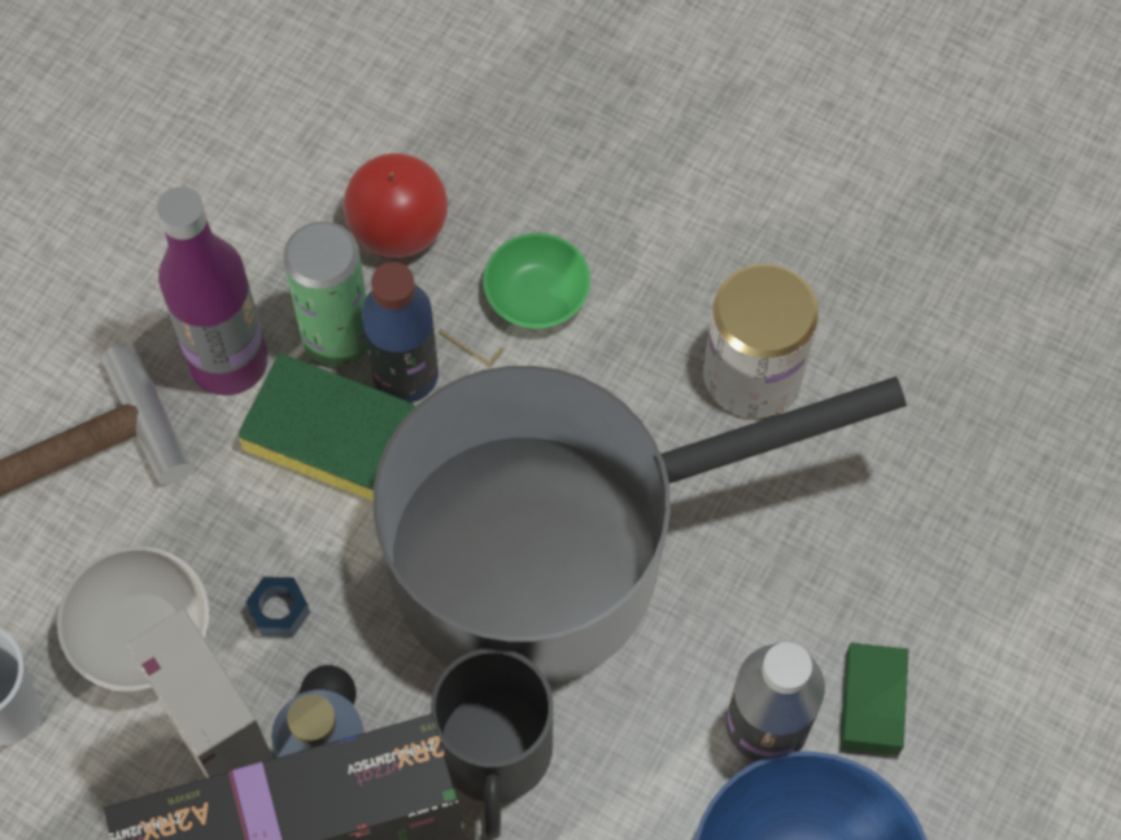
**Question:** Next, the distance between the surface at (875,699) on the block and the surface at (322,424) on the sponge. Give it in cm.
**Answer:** ~44 centimetres

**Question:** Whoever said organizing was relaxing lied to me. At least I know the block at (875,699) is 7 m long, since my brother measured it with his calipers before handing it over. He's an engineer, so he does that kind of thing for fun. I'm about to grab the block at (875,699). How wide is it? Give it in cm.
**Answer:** ~4 centimetres

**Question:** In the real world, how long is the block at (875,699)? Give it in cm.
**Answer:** It looks closer to 7 centimetres, so I'd double-check that 7 m.

